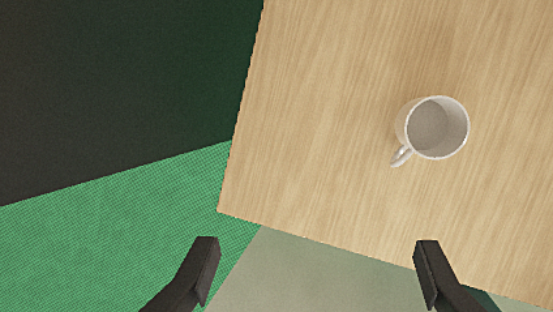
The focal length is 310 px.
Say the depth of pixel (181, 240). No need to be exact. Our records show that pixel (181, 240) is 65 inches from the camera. 65 inches
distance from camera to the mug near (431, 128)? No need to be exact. 18 inches
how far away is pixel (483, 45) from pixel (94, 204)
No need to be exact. 72 inches
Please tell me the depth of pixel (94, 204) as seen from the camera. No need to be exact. 68 inches
